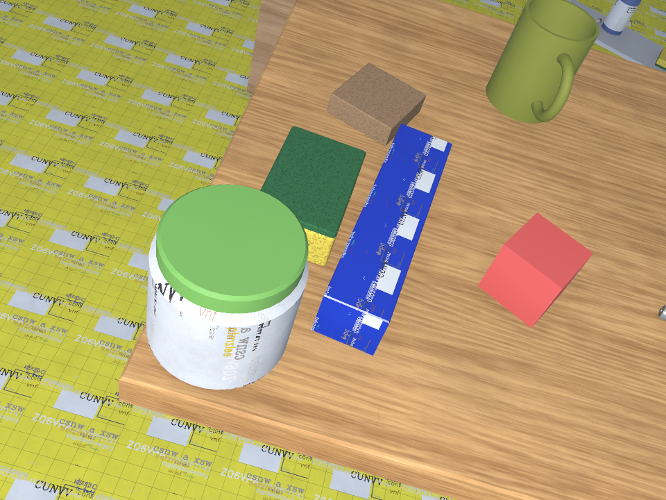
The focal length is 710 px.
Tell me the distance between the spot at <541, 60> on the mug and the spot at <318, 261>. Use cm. It comes to 28.6 centimetres.
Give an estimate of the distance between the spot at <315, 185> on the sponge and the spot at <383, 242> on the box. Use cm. Close to 6.6 centimetres.
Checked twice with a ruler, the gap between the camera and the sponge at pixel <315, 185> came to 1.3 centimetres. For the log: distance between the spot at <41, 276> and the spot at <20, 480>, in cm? Roughly 44.8 centimetres.
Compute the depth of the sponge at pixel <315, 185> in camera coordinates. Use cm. I think there's been a mix-up: it looks like 50 centimetres, not 1.3 centimetres.
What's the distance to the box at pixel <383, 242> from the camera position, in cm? About 47.6 centimetres from the camera.
